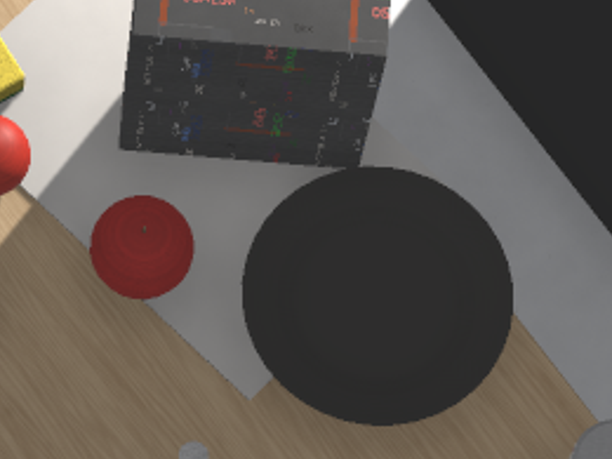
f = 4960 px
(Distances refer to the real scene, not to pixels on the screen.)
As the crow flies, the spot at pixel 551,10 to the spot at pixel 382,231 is 0.67 meters.
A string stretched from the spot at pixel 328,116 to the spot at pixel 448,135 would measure 0.98 meters.
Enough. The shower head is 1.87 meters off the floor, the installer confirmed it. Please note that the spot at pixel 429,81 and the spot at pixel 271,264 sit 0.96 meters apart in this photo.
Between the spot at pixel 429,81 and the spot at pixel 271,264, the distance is 0.96 meters.
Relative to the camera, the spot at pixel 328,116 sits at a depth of 4.01 meters.
